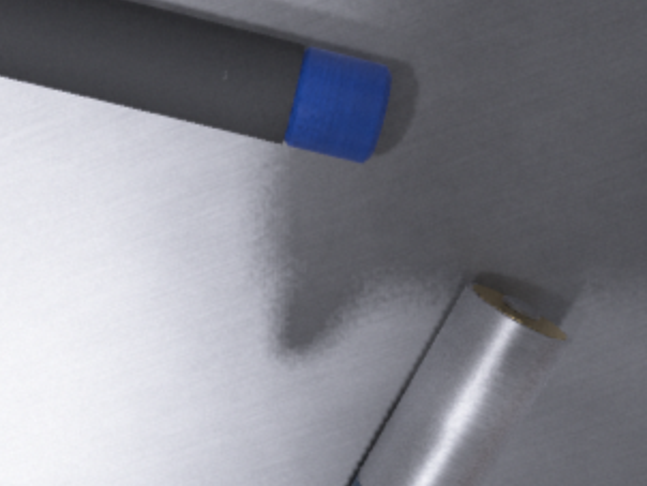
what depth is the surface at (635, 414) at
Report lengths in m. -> 0.183
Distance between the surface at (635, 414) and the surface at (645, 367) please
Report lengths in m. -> 0.01
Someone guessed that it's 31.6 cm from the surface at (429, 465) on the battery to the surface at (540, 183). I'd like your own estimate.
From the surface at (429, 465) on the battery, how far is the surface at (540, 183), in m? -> 0.055
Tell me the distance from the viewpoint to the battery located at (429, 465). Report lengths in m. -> 0.161
